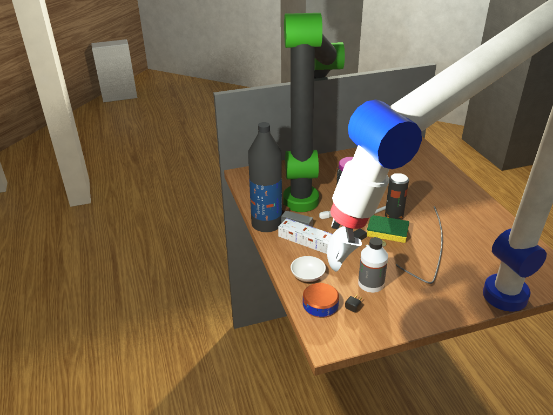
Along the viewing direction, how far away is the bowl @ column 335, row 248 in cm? Approx. 93.8 centimeters.
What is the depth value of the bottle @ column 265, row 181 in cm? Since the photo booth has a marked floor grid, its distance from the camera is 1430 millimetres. 143 centimeters.
